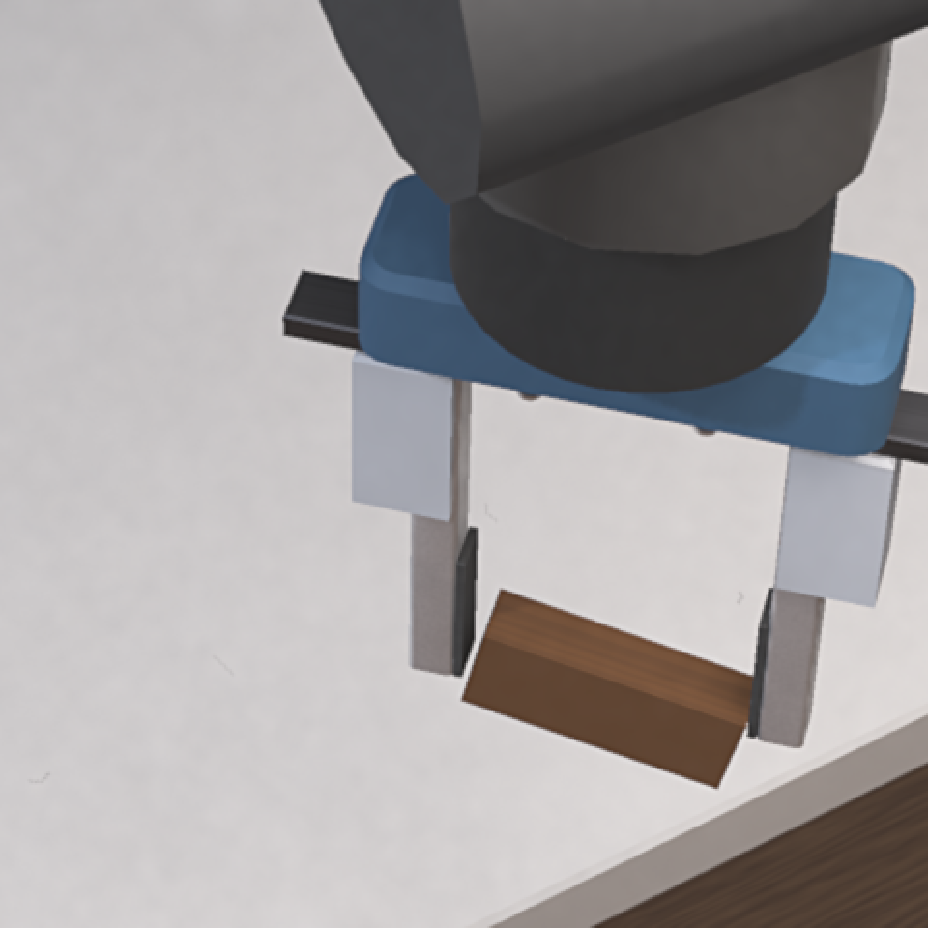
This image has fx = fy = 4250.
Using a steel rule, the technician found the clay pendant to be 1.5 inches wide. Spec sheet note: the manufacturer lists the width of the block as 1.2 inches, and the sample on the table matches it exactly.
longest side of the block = 2.7 inches.
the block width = 1.2 inches.
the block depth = 41.1 inches.
